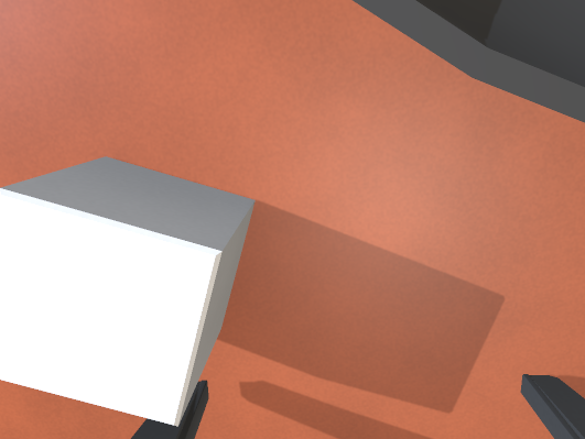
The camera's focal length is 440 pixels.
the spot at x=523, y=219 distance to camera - 8.7 cm
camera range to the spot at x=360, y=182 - 8.8 cm
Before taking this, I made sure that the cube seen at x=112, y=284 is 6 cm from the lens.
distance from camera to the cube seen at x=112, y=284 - 6 cm
